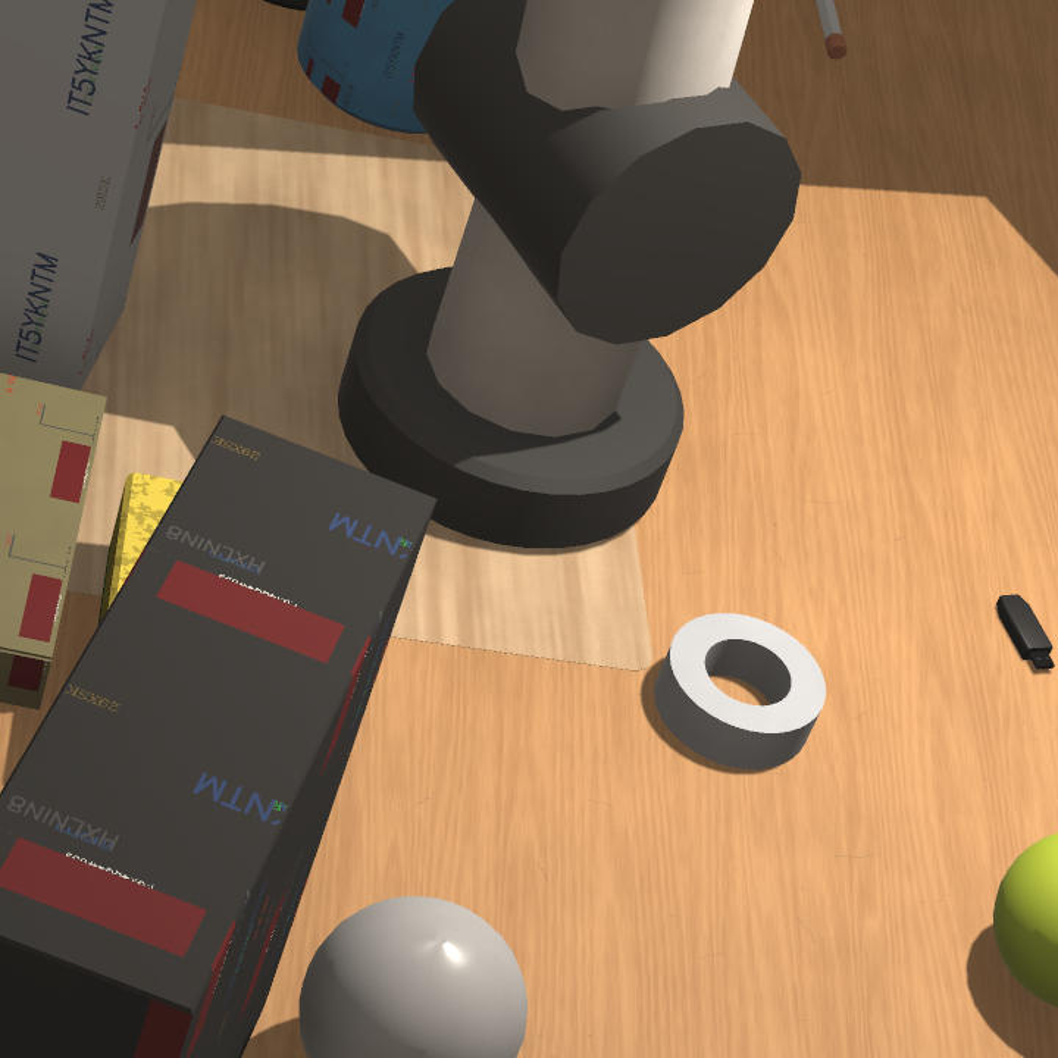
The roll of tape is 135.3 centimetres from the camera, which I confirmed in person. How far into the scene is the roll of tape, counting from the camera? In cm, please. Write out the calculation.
Distance from the camera = 135.3 cm (given)
So the depth is 135.3 cm.
